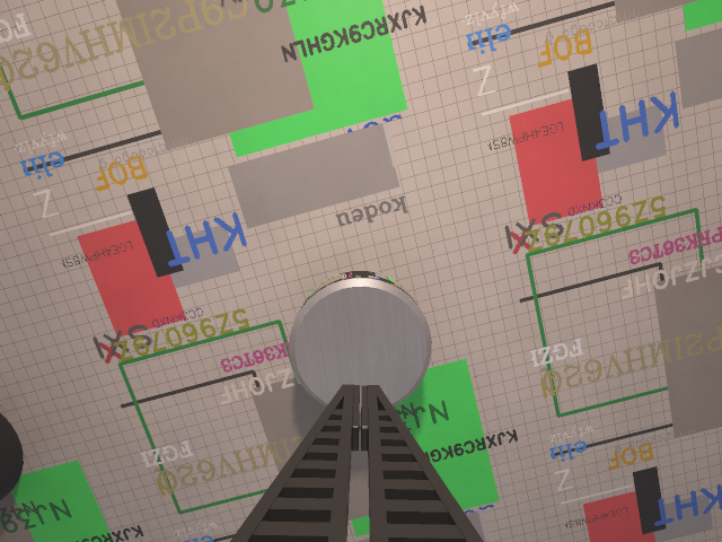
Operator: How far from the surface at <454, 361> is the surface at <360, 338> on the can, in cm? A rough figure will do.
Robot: 8 cm.
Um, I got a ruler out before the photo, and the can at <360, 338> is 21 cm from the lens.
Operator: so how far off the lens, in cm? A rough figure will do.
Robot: 21 cm.
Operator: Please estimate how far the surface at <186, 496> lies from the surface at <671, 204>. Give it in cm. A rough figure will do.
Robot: 39 cm.
